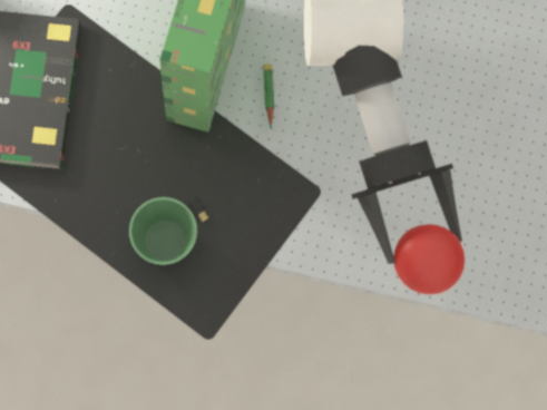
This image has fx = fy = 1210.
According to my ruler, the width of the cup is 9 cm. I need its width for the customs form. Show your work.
Real size: about 9.0 cm, as given
No estimate is needed, so the answer is 9.0 cm.
